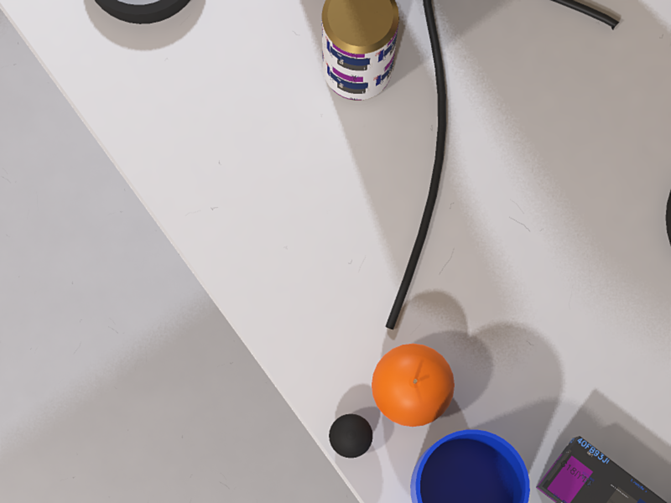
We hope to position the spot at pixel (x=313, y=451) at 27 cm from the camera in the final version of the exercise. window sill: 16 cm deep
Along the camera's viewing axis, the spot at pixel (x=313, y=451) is 179 cm out.
